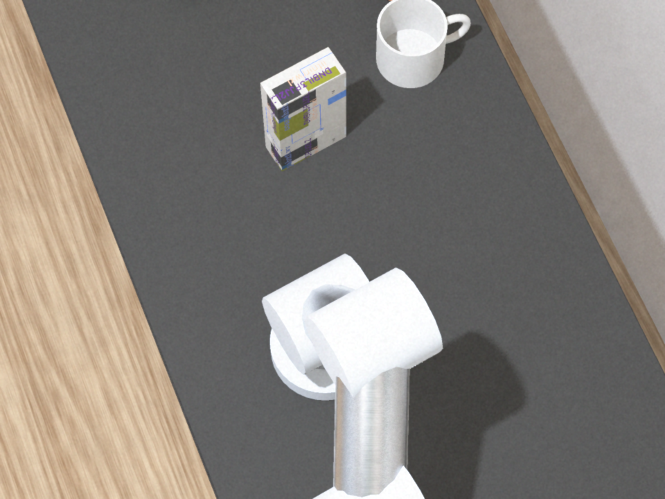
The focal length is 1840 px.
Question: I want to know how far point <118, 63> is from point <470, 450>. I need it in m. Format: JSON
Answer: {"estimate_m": 0.69}

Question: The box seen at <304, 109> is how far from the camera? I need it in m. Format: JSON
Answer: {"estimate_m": 2.24}

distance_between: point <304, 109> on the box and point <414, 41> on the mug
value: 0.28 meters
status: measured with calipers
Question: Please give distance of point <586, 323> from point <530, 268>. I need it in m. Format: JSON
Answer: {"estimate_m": 0.11}

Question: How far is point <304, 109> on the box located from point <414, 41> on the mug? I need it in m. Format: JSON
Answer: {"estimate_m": 0.28}

